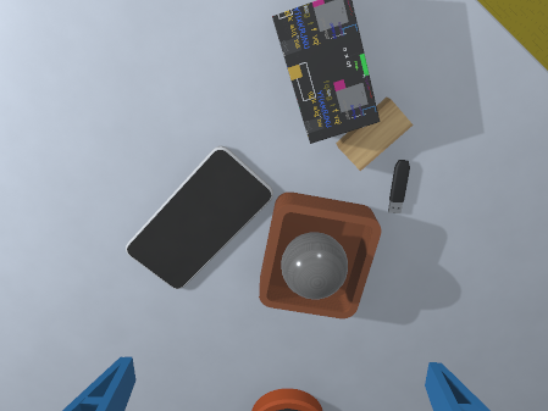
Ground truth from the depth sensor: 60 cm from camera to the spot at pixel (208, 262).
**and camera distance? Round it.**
60 cm

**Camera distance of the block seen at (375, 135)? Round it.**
52 cm

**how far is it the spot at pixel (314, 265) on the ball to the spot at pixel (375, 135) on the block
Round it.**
17 cm

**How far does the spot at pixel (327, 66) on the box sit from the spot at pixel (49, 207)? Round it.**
40 cm

